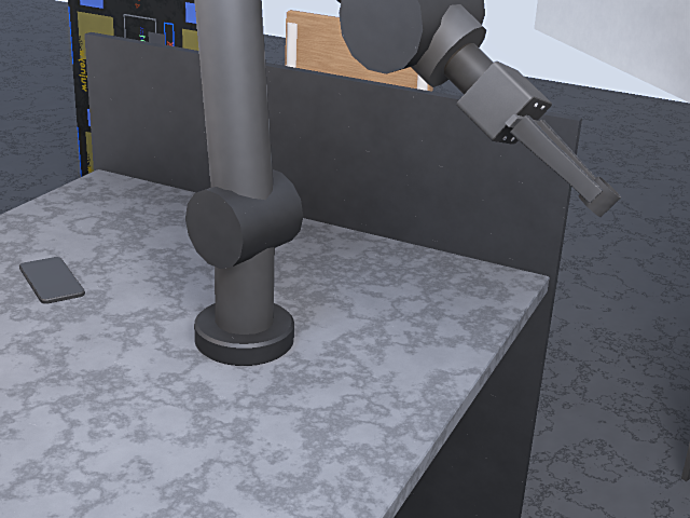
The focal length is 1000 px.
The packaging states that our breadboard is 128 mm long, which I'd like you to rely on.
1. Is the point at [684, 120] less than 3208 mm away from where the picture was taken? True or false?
False.
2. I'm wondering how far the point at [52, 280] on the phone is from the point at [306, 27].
Estimated: 1279 mm.
